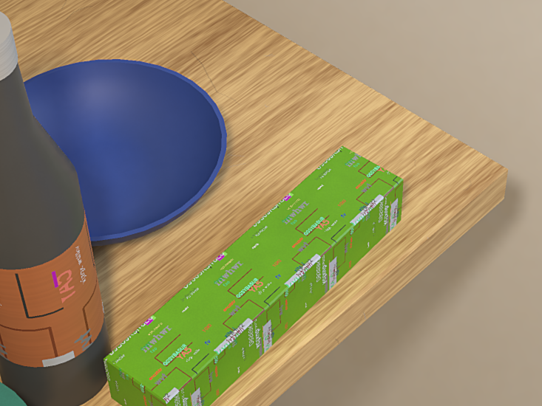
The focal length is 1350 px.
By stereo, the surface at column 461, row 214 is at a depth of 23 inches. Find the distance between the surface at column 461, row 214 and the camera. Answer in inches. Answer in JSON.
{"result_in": 23}
